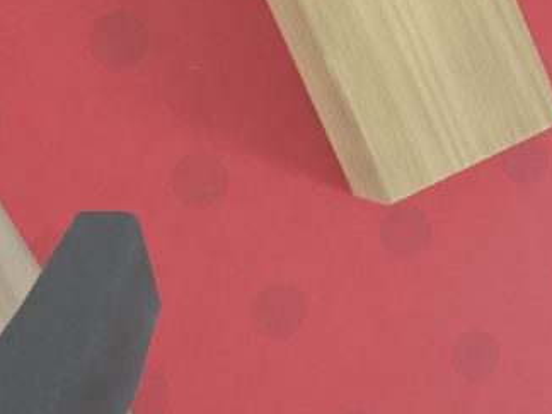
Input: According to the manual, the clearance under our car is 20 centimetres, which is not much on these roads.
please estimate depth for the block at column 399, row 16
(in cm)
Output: ~16.8 centimetres.
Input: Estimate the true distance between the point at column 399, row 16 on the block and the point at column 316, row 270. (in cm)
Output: ~8.4 centimetres.
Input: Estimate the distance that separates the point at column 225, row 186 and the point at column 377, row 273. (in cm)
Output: ~5.4 centimetres.
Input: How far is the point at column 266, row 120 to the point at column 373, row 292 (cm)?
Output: ~6.3 centimetres.
